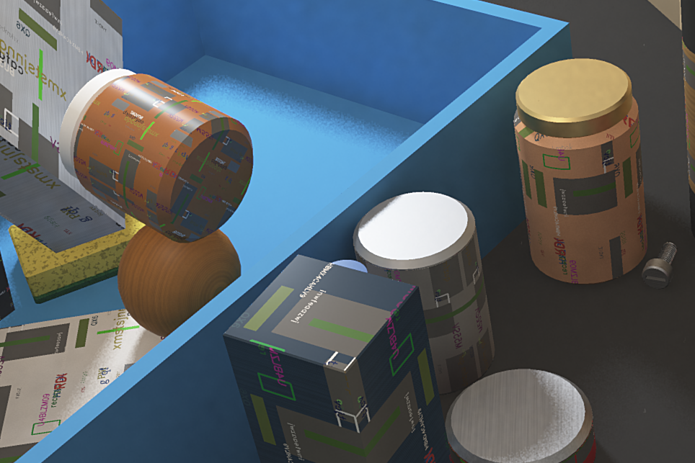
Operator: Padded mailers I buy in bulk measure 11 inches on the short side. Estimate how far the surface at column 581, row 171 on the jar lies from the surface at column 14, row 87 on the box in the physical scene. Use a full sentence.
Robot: In the real scene, the surface at column 14, row 87 on the box and the surface at column 581, row 171 on the jar are separated by 14.6 inches, point to point.
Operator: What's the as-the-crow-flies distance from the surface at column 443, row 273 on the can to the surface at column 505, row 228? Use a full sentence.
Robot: The segment joining the surface at column 443, row 273 on the can and the surface at column 505, row 228 has a length of 7.2 inches.
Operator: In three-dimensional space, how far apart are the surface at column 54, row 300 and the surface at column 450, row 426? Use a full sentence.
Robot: The 3D distance between the surface at column 54, row 300 and the surface at column 450, row 426 comes to 13.9 inches.
